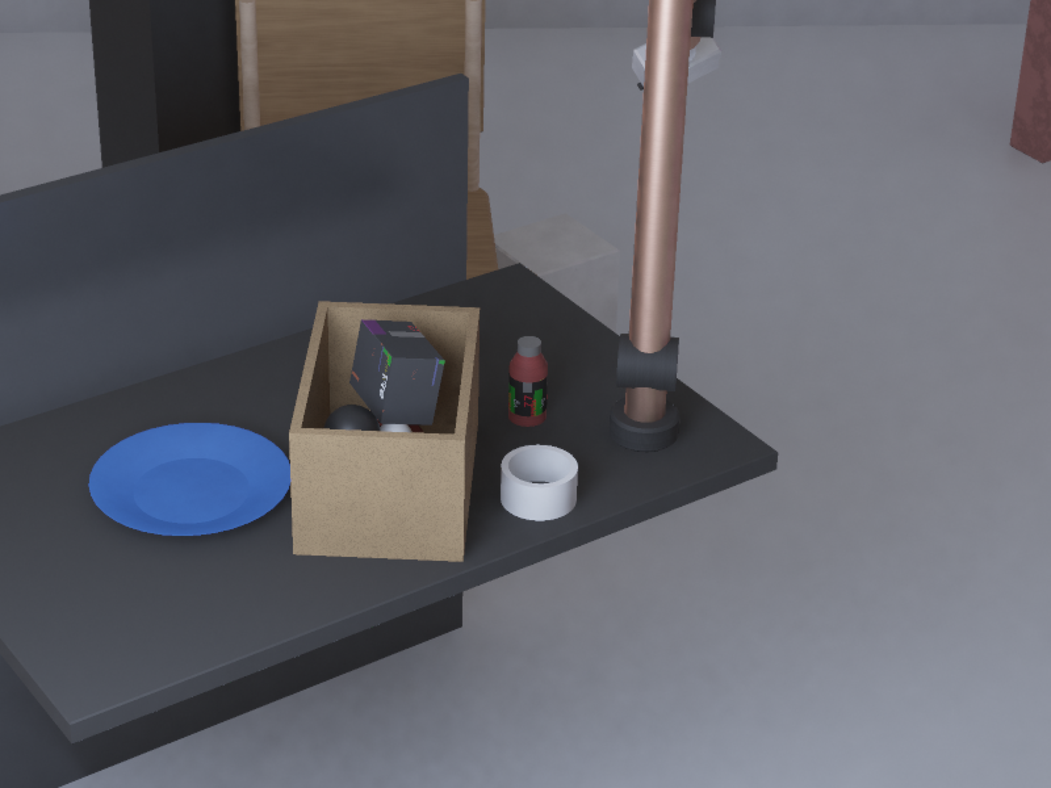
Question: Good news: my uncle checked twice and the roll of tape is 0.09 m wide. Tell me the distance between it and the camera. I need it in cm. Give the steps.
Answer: Actual size = 9.0 cm, as given
Opposite edges: (501, 482), (576, 482)
Size in the image = 576 - 501 = 75 px
Focal length ≈ 2430 px
Depth = focal length * actual size / size in the image = 2430 * 9.0 / 75 = 291.6 cm
